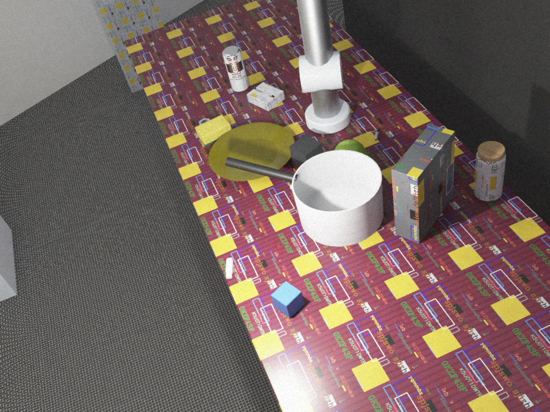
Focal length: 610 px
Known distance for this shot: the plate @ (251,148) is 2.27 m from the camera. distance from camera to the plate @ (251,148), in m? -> The camera is 2.27m from the plate @ (251,148).
